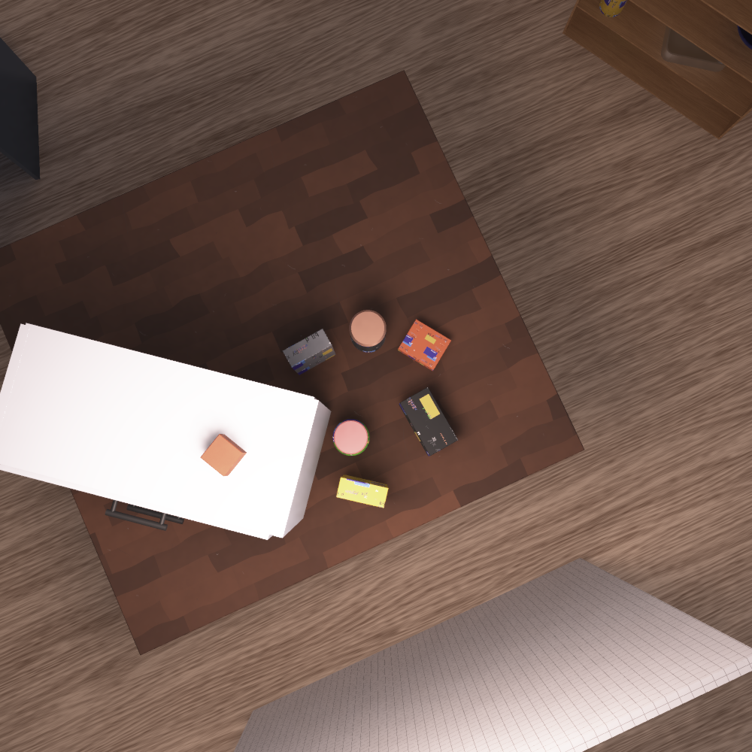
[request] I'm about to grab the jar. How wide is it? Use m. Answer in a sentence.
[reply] For the jar, the width is 0.07 m.
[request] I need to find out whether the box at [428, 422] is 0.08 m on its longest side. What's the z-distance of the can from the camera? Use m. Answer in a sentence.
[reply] Seen from the camera, the can lies at a depth of 1.7 m.
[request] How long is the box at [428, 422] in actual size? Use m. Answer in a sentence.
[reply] Along its longest axis, the box at [428, 422] measures 0.12 m.
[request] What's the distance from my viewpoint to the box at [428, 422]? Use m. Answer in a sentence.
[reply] In camera coordinates, the box at [428, 422] has a depth of 1.72 m.
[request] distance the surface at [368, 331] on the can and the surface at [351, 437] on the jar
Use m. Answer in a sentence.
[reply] Going straight from the surface at [368, 331] on the can to the surface at [351, 437] on the jar covers 0.21 m.
